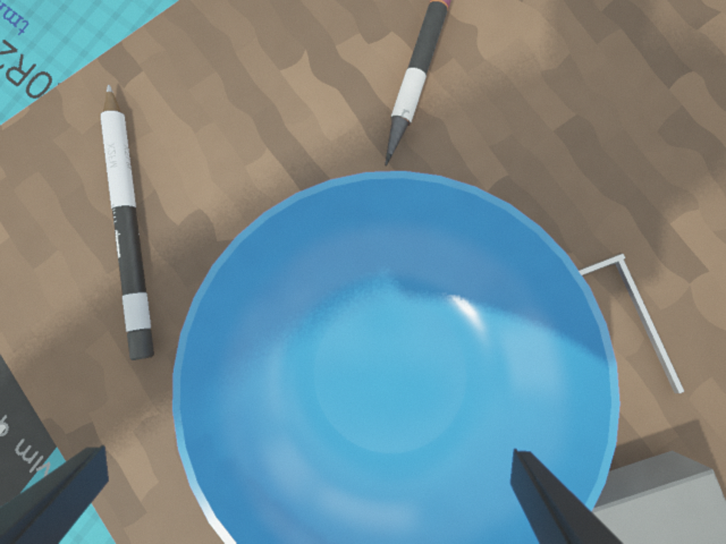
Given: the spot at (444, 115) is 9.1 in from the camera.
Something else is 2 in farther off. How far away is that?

11.1 in.

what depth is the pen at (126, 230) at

8.7 in.

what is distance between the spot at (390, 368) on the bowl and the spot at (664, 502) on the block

4.8 in.

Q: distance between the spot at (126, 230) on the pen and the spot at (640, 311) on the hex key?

9.8 in.

